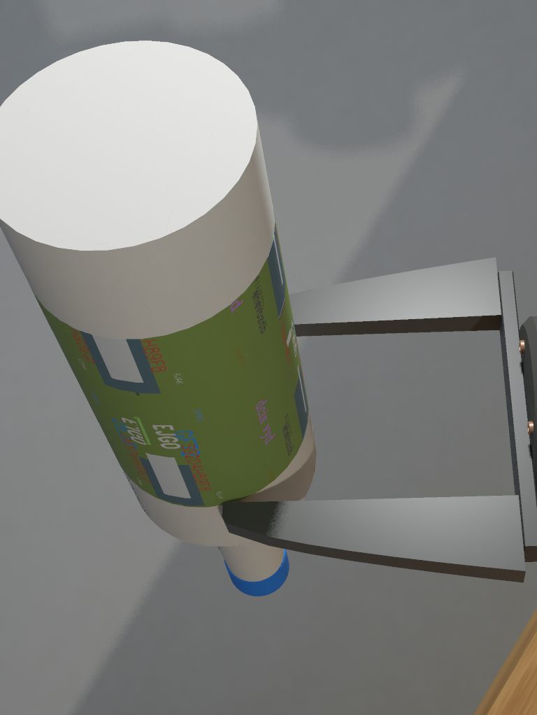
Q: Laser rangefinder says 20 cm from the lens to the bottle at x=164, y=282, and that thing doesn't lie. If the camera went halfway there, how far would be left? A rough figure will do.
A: 10 cm
